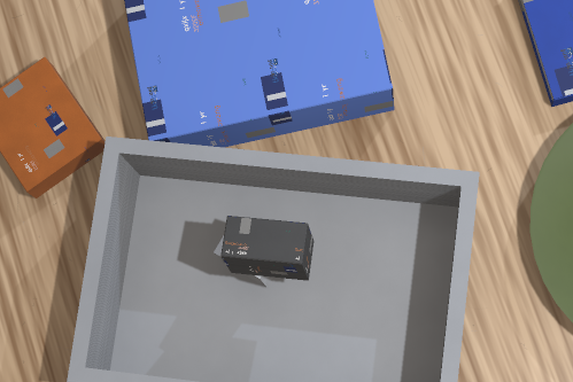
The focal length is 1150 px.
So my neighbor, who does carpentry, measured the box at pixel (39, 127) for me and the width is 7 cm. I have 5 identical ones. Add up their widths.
35 cm
